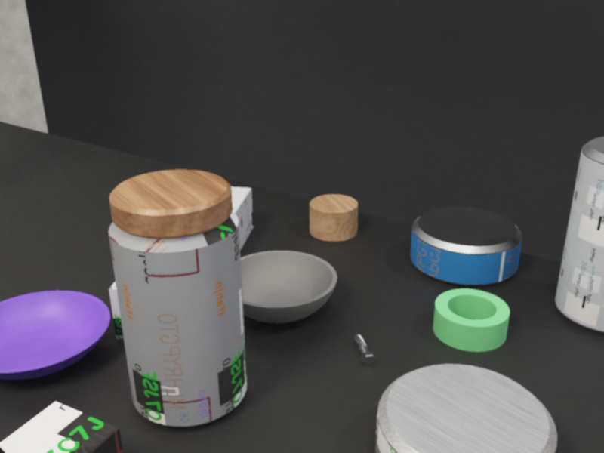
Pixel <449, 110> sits 86 cm from the camera.
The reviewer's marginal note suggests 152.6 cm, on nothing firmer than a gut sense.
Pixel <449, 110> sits 86 cm from the camera.
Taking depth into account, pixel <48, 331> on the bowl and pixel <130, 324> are 13.5 cm apart.
